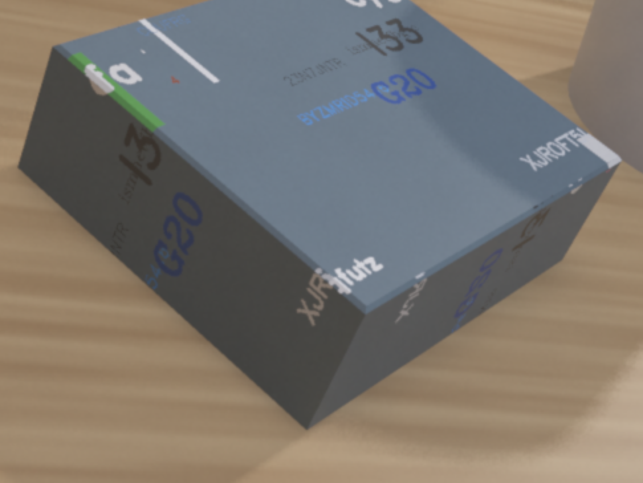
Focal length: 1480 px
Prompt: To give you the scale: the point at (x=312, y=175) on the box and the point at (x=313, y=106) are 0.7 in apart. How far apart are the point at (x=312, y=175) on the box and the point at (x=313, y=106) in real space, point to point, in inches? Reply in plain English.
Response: The point at (x=312, y=175) on the box and the point at (x=313, y=106) are 0.7 in apart.

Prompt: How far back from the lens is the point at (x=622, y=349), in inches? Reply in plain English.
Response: The range from the camera to the point at (x=622, y=349) is 9.9 in.

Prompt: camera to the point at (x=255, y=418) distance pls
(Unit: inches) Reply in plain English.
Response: Relative to the camera, the point at (x=255, y=418) sits at a depth of 8.2 in.

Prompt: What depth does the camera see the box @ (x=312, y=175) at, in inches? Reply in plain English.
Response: The camera depth at the box @ (x=312, y=175) is 8.4 in.

